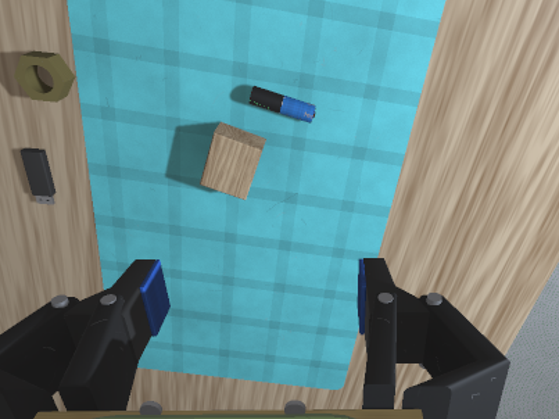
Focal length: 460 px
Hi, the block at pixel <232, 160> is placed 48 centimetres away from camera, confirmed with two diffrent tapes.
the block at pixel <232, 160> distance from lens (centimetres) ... 48
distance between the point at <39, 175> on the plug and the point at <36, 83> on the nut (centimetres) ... 10
